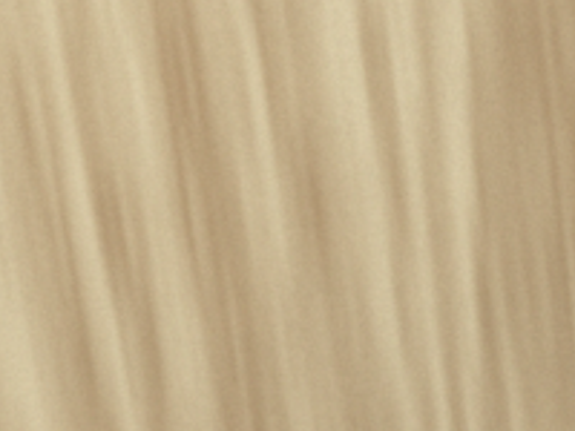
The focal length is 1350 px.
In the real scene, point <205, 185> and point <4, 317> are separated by 2.3 centimeters, point to point.
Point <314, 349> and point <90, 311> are 2.2 centimeters apart.
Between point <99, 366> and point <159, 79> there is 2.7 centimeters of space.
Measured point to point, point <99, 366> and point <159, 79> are 2.7 centimeters apart.
